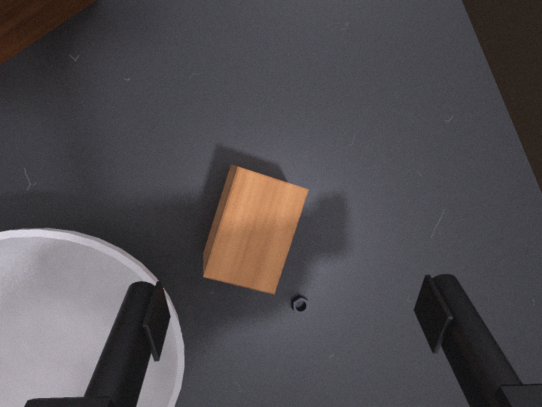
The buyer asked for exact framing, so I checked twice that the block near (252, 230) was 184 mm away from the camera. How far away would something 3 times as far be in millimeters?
That would be 552 mm.
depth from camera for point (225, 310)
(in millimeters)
Depth: 236 mm.
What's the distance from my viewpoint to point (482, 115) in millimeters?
It's 253 mm away.
